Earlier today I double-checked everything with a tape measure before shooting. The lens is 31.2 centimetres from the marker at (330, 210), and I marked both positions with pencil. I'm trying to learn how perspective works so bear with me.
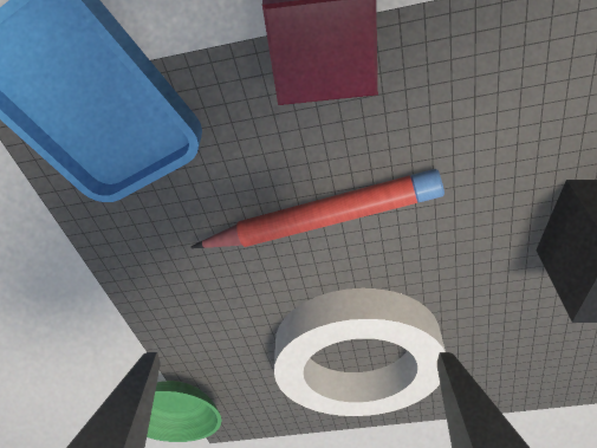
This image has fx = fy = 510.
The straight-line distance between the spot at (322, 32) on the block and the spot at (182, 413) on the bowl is 40.3 centimetres.
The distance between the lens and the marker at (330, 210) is 31.2 centimetres.
